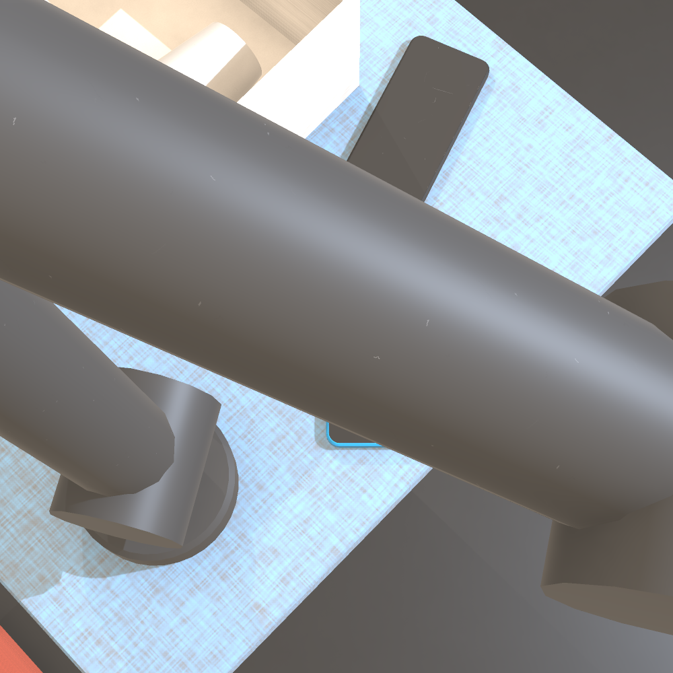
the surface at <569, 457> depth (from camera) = 328 mm.
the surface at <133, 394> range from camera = 664 mm.
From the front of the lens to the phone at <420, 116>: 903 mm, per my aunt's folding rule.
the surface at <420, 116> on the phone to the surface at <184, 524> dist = 371 mm.
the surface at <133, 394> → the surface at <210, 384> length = 213 mm.
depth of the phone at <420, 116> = 903 mm.
